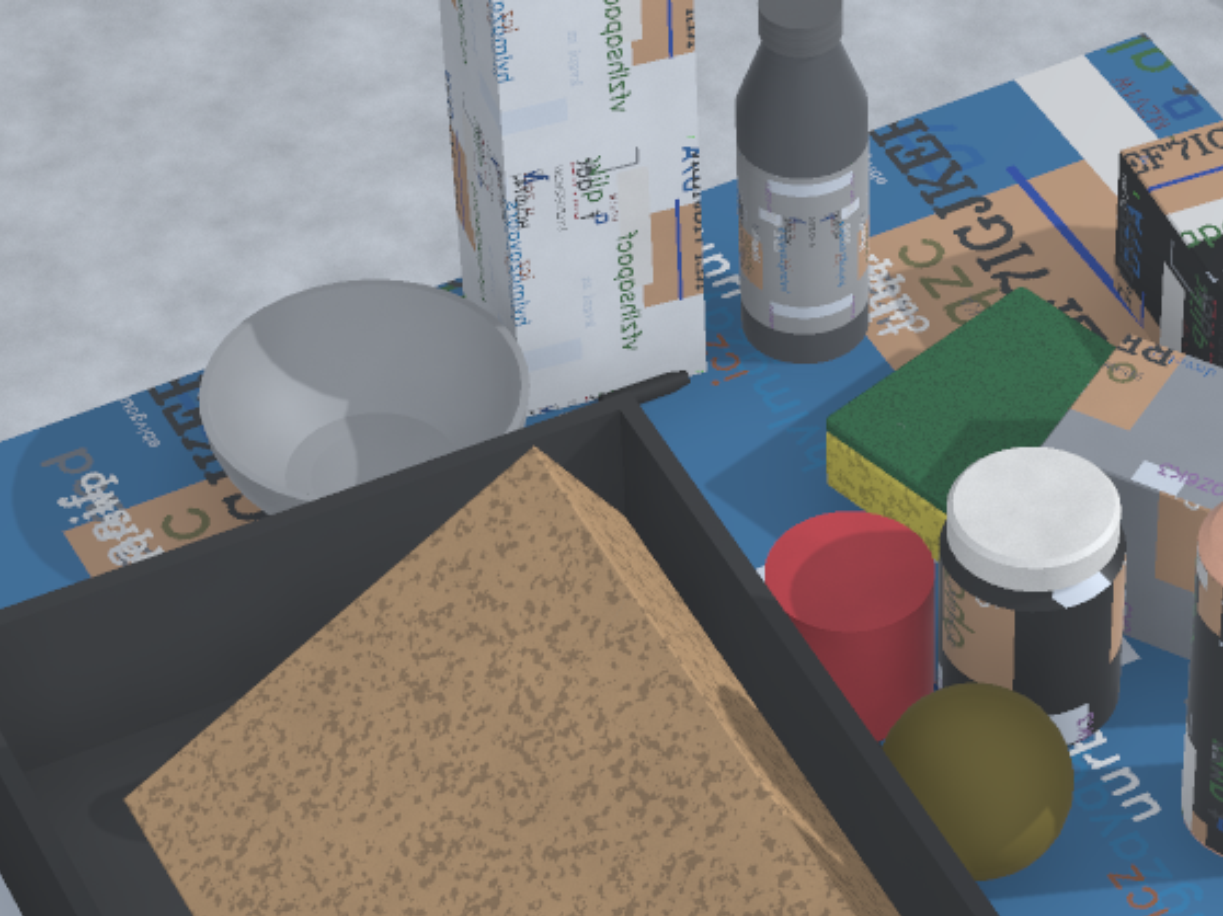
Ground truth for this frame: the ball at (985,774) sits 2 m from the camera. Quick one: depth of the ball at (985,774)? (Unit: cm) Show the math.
Distance from the camera ≈ 200.0 cm (from the question)
No estimate is needed, so the answer is 200.0 cm.
